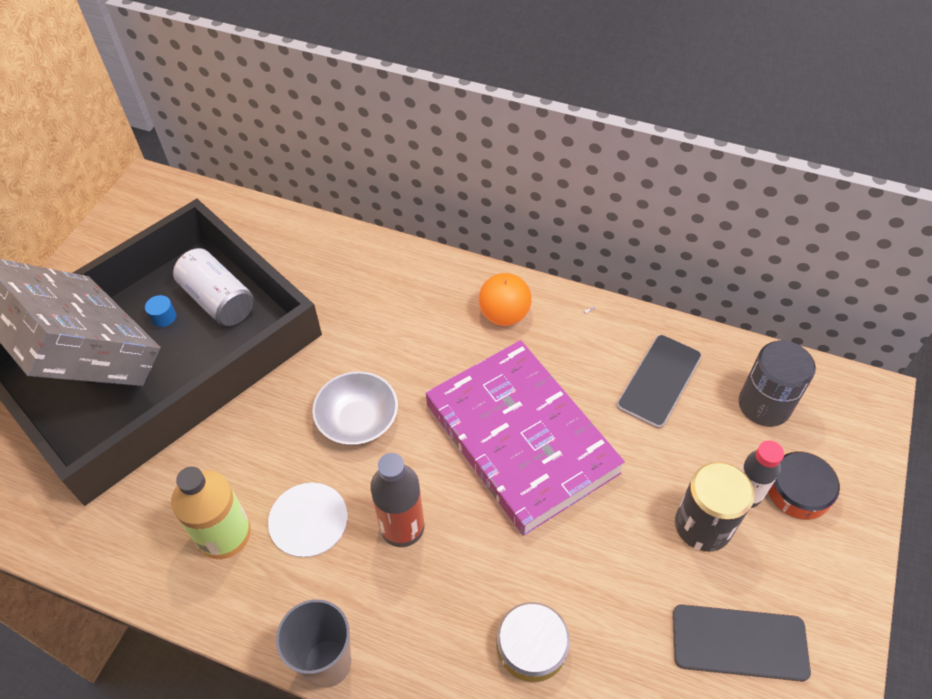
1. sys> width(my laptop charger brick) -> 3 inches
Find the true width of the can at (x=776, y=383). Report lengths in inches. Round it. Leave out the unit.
3
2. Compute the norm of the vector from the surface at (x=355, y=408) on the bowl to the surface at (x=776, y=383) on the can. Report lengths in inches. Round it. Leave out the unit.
22
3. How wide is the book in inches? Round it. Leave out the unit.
7
